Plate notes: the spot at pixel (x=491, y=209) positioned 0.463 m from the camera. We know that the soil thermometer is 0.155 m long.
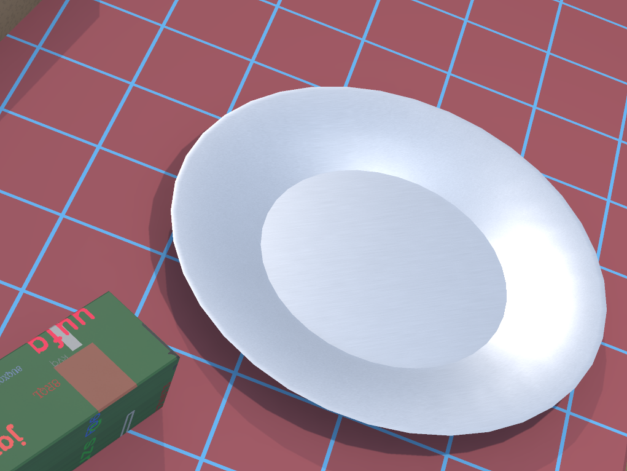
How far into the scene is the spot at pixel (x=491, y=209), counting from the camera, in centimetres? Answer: 46.3
